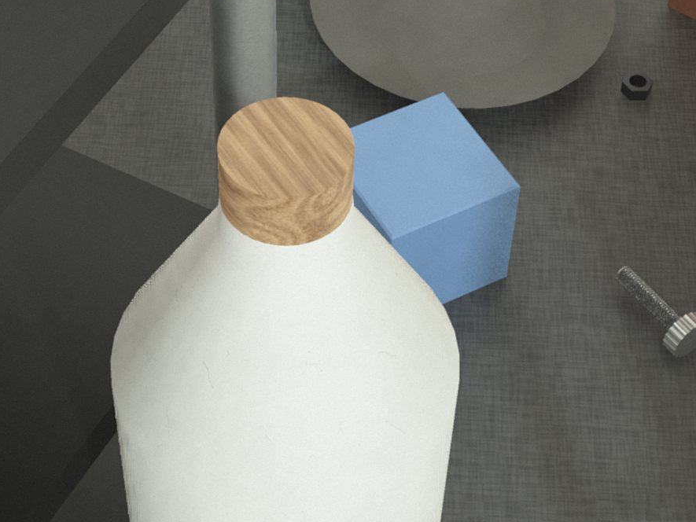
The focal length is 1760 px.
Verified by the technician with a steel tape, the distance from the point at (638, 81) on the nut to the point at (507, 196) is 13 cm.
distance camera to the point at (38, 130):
36 cm
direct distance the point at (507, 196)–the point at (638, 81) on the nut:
13 cm
